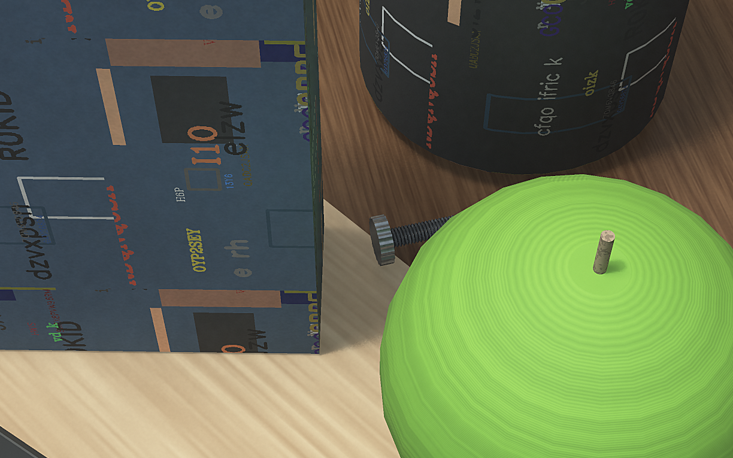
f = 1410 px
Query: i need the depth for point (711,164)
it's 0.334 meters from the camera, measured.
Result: 0.334 meters
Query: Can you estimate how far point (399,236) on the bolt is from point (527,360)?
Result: Approximately 0.087 meters
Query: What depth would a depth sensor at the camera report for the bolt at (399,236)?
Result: Approximately 0.312 meters
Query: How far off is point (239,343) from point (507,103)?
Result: Approximately 0.077 meters
